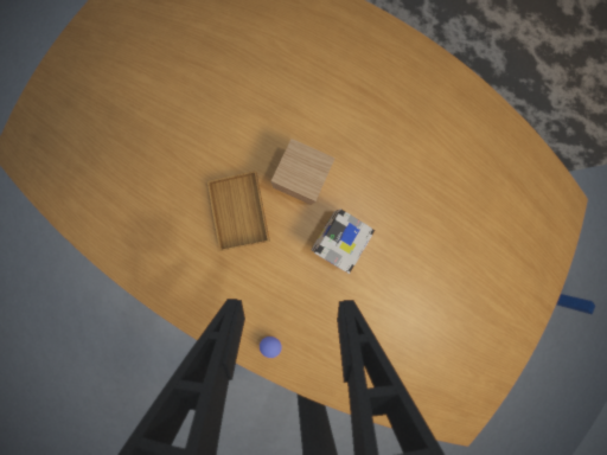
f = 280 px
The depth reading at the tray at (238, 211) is 0.366 m.
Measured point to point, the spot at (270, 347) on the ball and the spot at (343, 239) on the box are 0.169 m apart.
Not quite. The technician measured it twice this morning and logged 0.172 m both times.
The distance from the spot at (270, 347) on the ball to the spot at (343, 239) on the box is 0.172 m.
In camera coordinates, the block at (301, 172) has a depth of 0.324 m.
